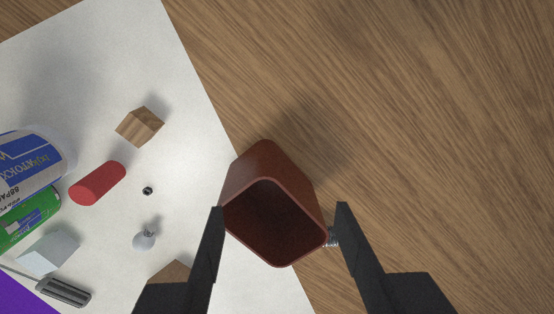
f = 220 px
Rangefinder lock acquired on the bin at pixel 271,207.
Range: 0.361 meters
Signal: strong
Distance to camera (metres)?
0.361 meters
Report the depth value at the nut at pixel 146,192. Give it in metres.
Around 0.339 meters
